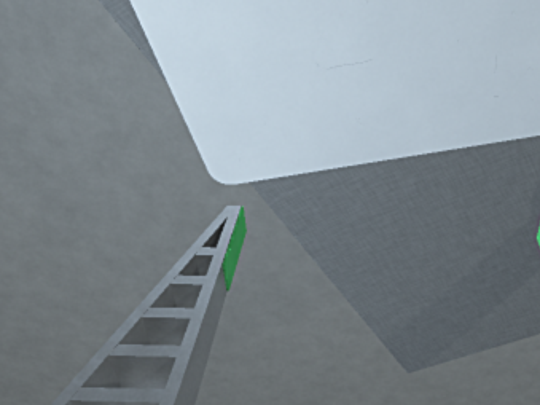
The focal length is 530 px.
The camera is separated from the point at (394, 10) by 35 cm.
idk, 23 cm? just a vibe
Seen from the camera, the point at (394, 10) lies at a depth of 35 cm.
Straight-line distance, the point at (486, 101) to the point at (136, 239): 148 cm.
